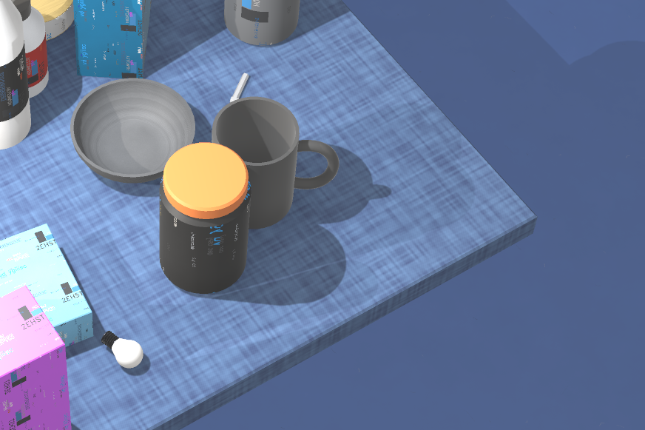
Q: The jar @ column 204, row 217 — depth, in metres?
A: 1.48
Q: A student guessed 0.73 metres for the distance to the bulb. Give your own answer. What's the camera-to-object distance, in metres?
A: 1.51
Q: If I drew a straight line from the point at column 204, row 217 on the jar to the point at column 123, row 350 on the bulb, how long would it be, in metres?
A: 0.13
